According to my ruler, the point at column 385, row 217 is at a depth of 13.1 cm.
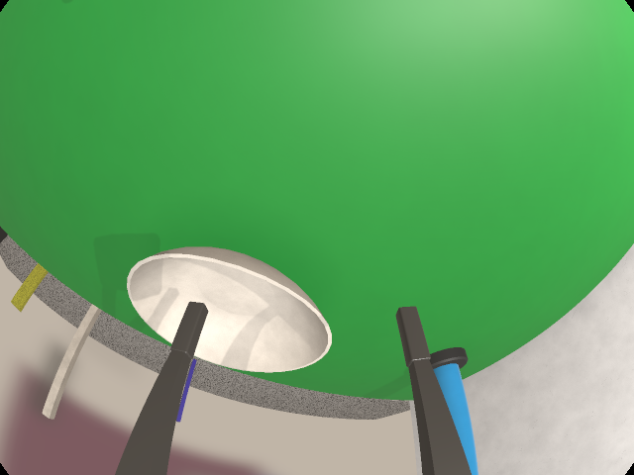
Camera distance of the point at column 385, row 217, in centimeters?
The camera is separated from the point at column 385, row 217 by 13.1 cm.
